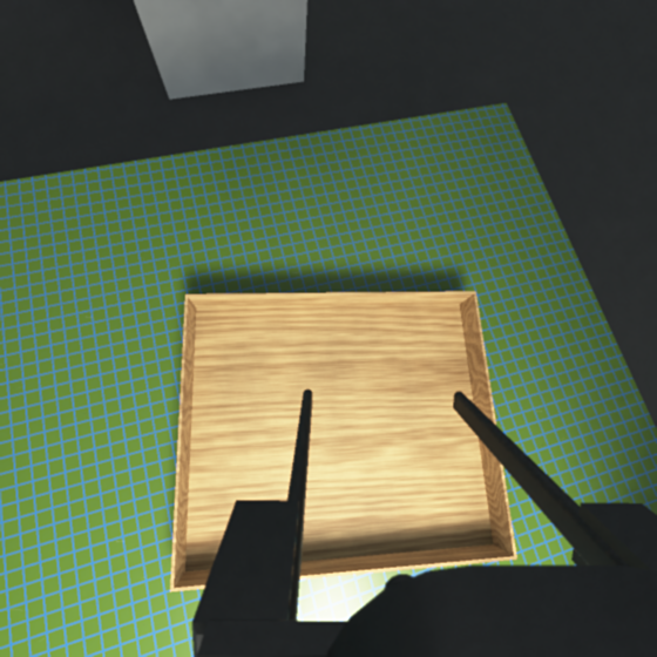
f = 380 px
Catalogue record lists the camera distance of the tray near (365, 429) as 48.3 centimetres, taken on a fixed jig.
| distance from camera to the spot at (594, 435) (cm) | 51.6 |
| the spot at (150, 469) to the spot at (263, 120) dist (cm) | 201.9 |
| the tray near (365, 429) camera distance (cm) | 48.3 |
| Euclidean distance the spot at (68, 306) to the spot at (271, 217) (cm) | 29.4 |
